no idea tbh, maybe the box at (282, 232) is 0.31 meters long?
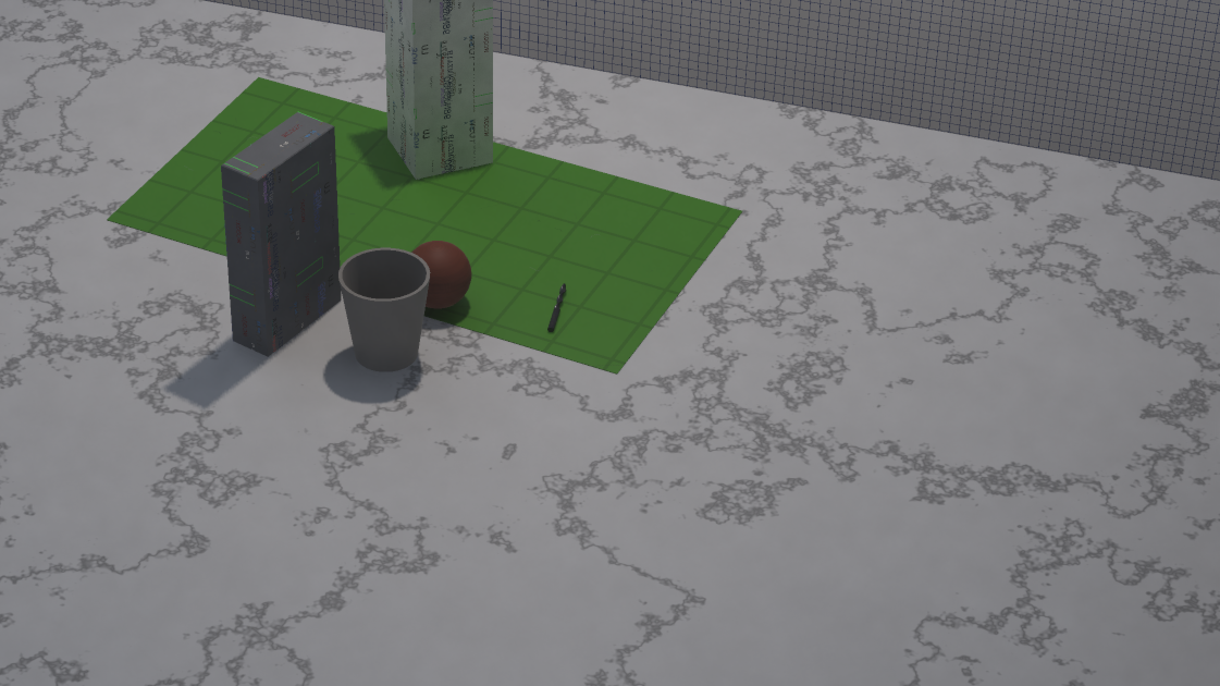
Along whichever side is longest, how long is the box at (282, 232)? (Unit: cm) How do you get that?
Distance from the camera ≈ 240.0 cm
Endpoints: (277, 126), (285, 342)
Apparent size = √((285 − 277)² + (342 − 126)²) = 216 px
Focal length ≈ 2970 px
True size = distance from the camera × apparent size ÷ focal length = 240.0 × 216 ÷ 2970 = 17.5 cm
